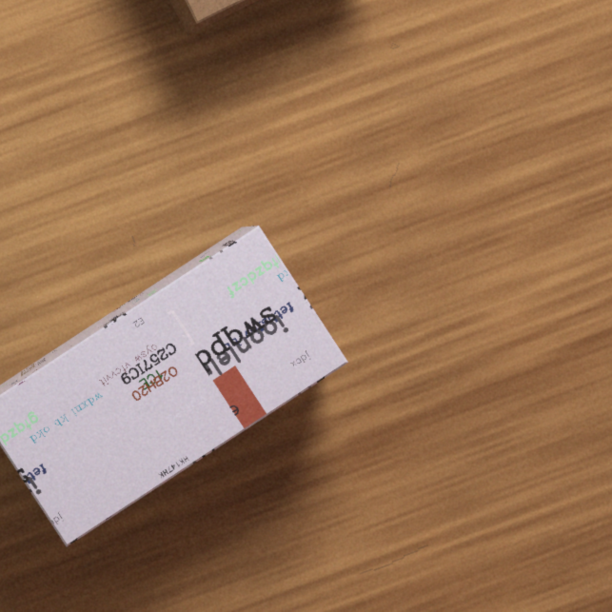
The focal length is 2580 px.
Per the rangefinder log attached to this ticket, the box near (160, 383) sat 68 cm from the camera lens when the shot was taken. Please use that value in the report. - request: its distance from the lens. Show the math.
Distance from the camera = 68.0 cm (your figure)
Answer: 68.0 cm
